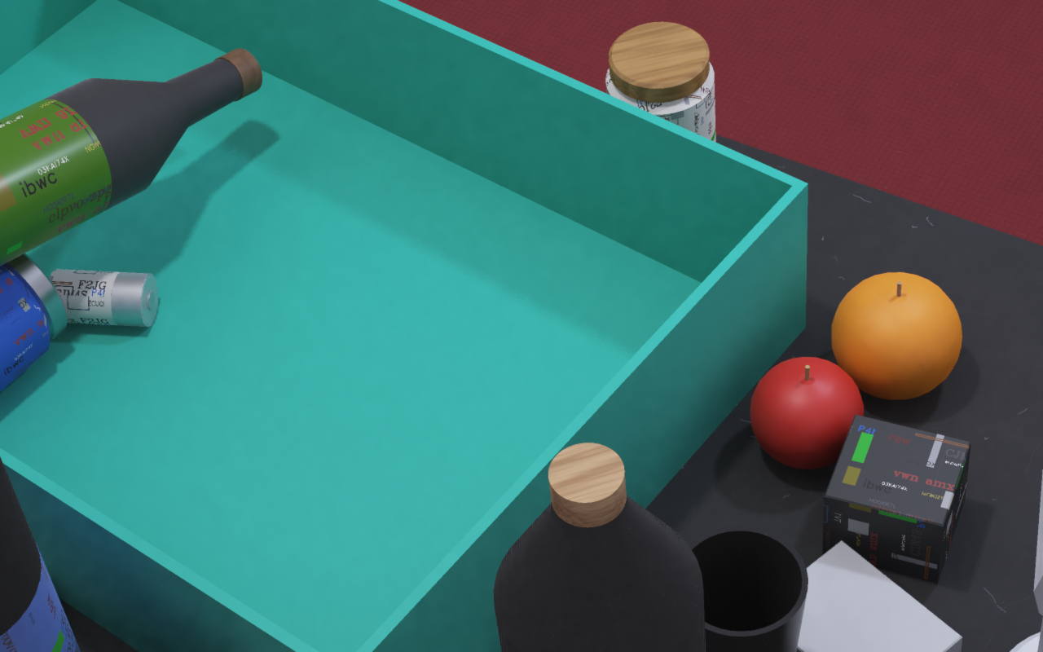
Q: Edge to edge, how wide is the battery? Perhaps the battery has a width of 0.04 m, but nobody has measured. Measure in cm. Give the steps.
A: Distance ≈ 134.9 cm
Edges: (101, 323), (104, 271)
Span in the image = √((104 - 101)² + (323 - 271)²) = 52 px
Focal length ≈ 2200 px
Real span = distance × span in the image / focal length = 134.9 × 52 / 2200 = 3.2 cm
